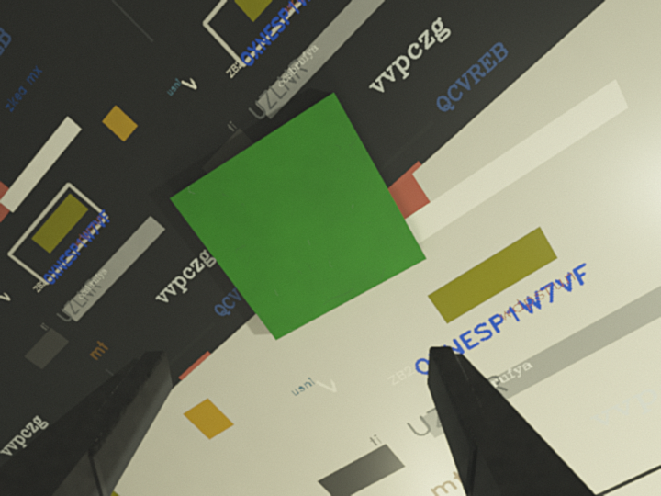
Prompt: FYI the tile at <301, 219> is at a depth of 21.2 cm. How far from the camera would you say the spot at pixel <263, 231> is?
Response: The z-distance from the camera to the spot at pixel <263, 231> is 21.4 cm.

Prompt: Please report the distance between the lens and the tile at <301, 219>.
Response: The camera depth at the tile at <301, 219> is 21.2 cm.

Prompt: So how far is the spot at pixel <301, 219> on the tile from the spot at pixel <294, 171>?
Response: The direct distance between the spot at pixel <301, 219> on the tile and the spot at pixel <294, 171> works out to 2.6 cm.

